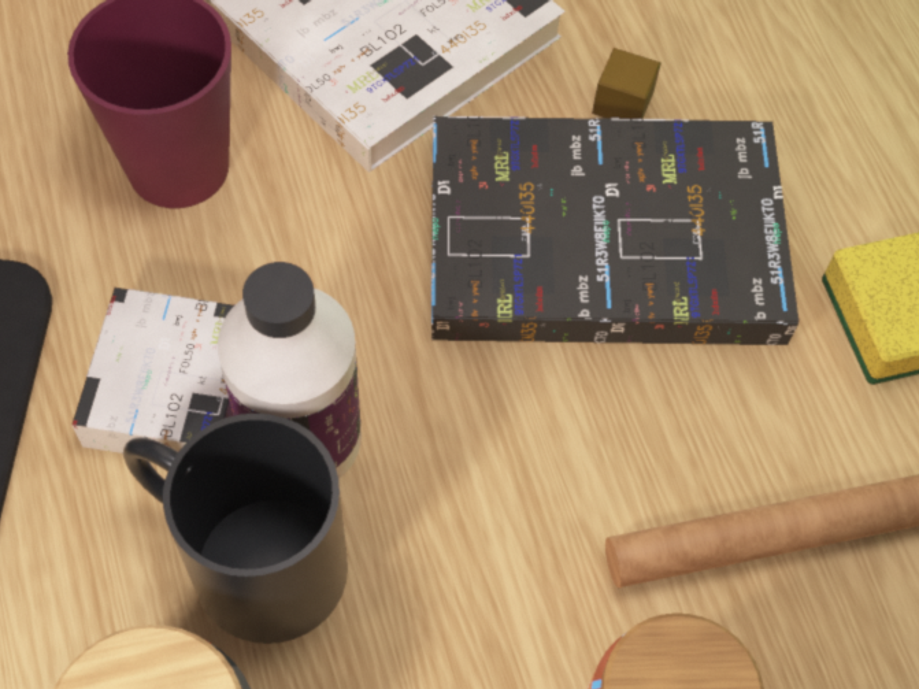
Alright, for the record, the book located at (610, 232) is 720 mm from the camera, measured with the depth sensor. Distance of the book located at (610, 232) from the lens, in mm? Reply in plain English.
720 mm, as you mentioned.
